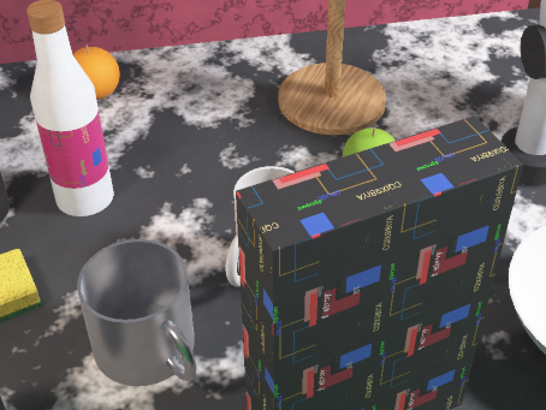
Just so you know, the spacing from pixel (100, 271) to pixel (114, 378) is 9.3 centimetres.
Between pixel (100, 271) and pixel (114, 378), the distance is 9.3 centimetres.
